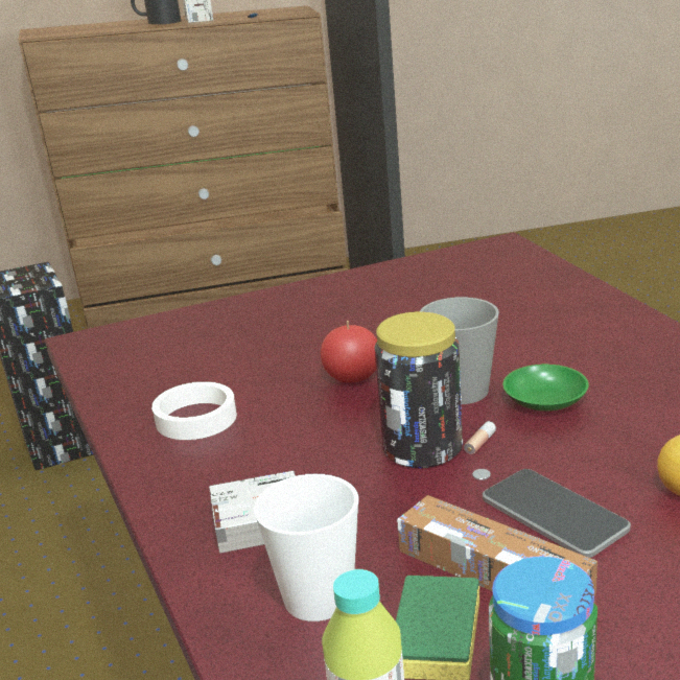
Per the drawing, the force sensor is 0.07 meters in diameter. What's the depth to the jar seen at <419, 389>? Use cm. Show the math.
Physical size ≈ 16.0 cm
Endpoints: (415, 312), (421, 467)
Apparent size = √((421 - 415)² + (467 - 312)²) = 155 px
Focal length ≈ 1010 px
Distance from the camera = focal length × physical size / apparent size = 1010 × 16.0 / 155 = 104.3 cm
